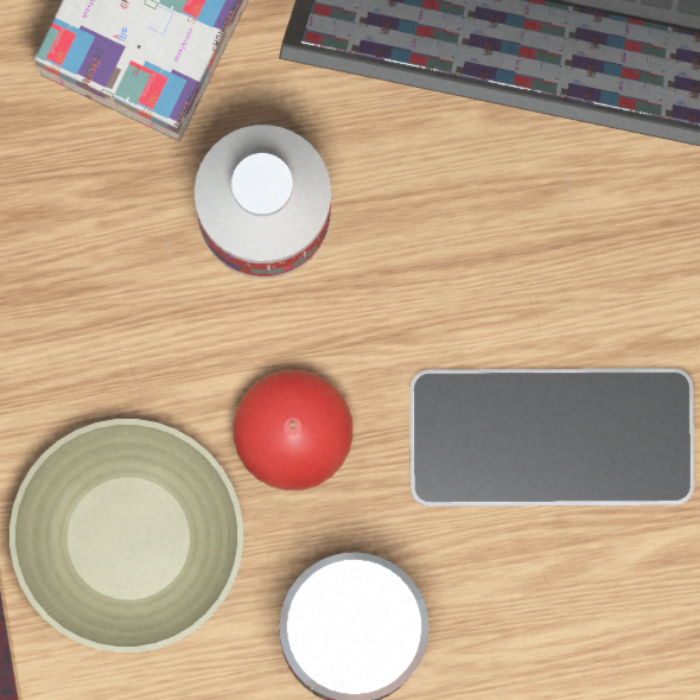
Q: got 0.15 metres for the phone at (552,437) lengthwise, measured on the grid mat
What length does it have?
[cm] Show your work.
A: Physical span = 15.0 cm (as stated)
There's nothing to calculate: the length is 15.0 cm.
